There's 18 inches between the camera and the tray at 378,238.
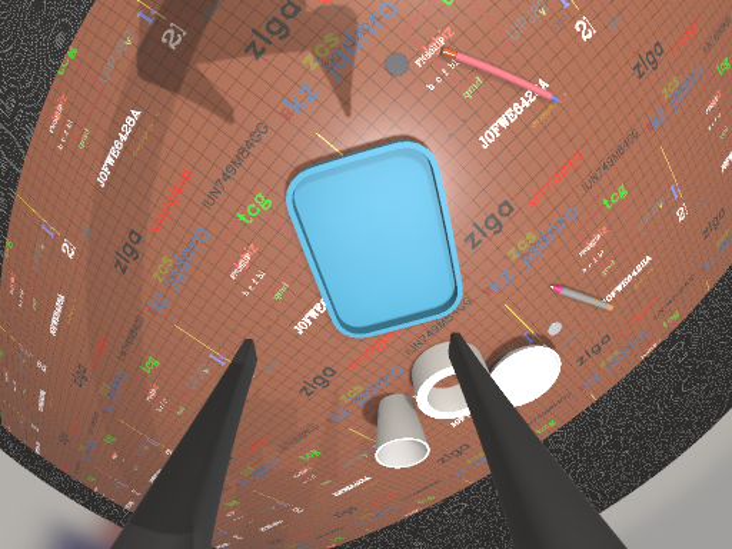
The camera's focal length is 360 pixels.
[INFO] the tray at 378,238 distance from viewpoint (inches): 18
